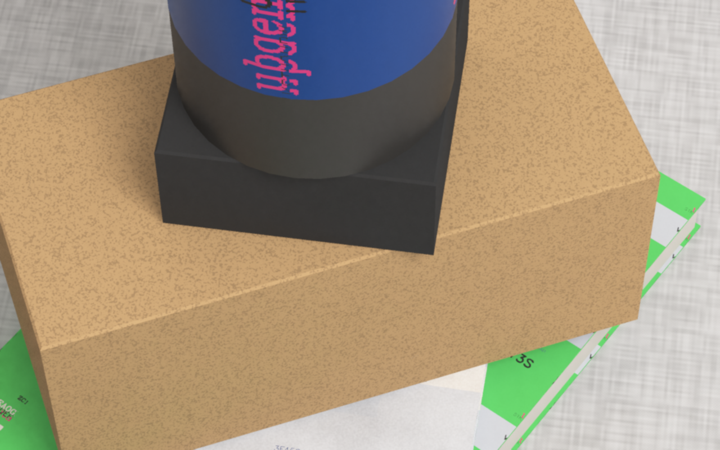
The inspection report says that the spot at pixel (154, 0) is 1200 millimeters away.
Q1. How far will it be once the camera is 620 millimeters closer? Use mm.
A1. 580 millimeters

